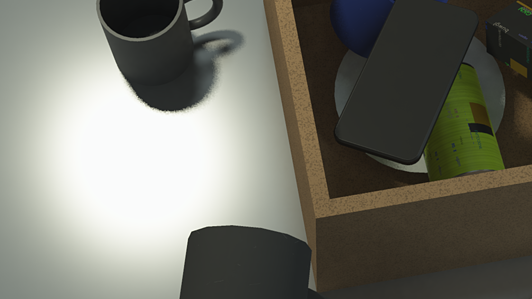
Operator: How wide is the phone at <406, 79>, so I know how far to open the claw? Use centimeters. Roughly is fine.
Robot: About 7 cm across.
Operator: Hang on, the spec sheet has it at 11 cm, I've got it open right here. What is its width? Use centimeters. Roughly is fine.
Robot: 11 cm wide.
